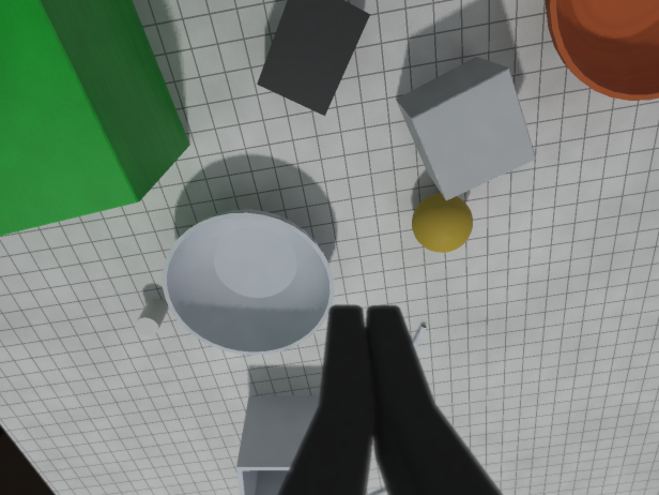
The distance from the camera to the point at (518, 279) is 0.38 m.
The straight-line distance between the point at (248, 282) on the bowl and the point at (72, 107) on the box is 0.2 m.
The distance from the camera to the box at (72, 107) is 0.2 m.
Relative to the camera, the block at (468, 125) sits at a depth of 0.26 m.
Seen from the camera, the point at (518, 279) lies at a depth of 0.38 m.
